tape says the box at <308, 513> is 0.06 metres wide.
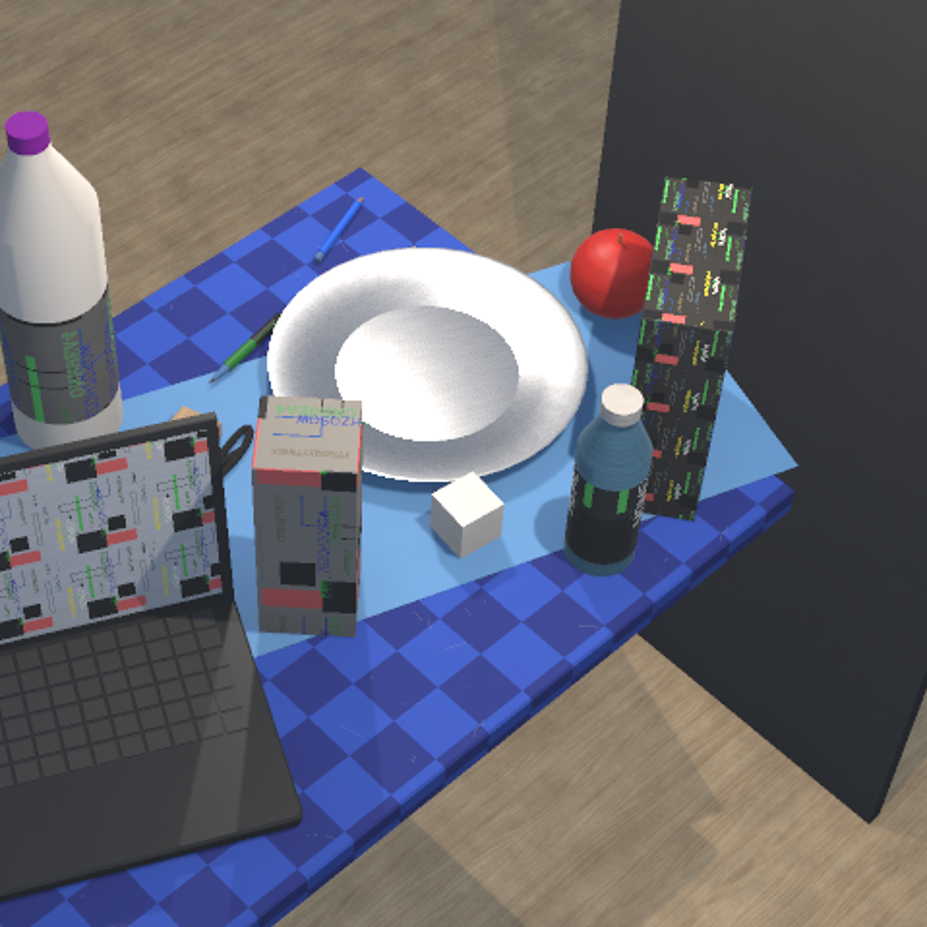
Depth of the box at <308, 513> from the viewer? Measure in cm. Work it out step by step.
Physical size ≈ 6.0 cm (from the question)
Opposite edges: (253, 515), (360, 516)
Size in pixels = sqrt((360 - 253)^2 + (516 - 515)^2) = 107 px
Focal length ≈ 2120 px
Distance = focal length * physical size / size in pixels = 2120 * 6.0 / 107 = 118.9 cm
